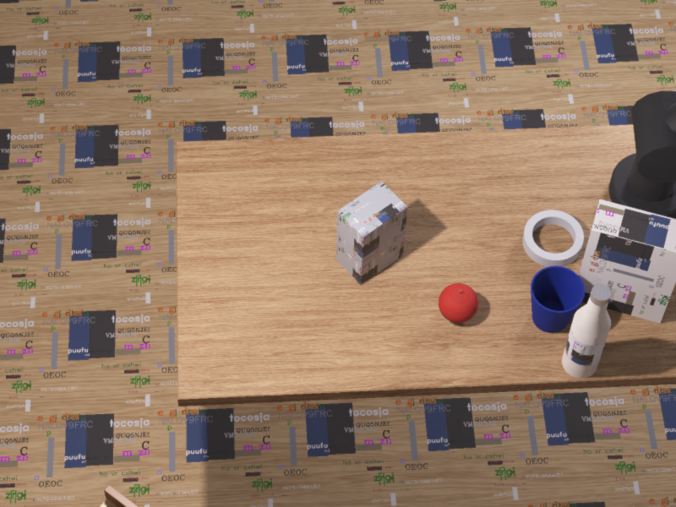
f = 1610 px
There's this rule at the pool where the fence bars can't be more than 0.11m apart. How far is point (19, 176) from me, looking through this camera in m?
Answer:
3.69m
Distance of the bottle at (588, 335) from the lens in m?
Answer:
2.56m
